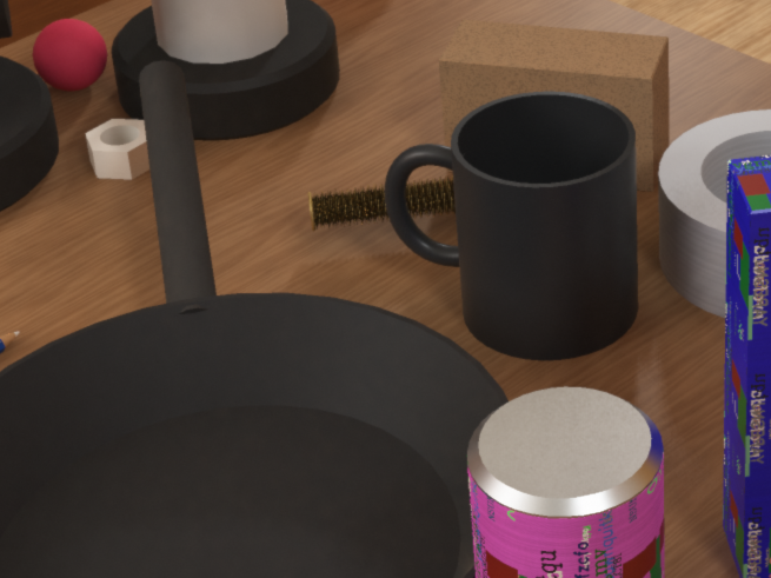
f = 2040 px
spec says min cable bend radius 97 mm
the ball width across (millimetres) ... 38
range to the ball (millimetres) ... 1107
